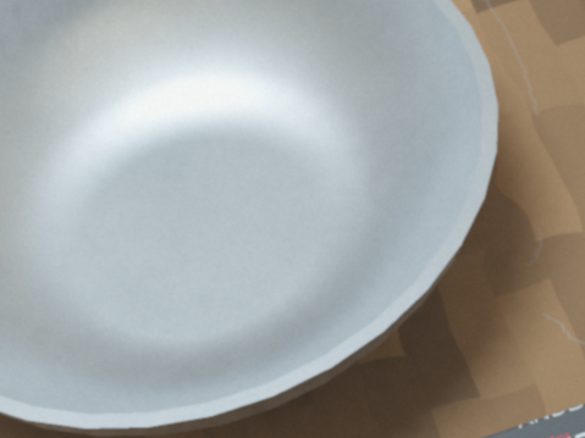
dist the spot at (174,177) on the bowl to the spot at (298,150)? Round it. 3 centimetres or so.
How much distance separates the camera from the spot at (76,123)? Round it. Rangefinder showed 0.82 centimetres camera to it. About 44 centimetres, going by the photo. Is 0.82 centimetres a typo?
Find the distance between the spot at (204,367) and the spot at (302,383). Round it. Somewhere around 5 centimetres.
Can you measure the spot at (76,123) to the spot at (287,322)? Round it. approx 8 centimetres
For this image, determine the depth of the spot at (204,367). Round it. Somewhere near 40 centimetres.
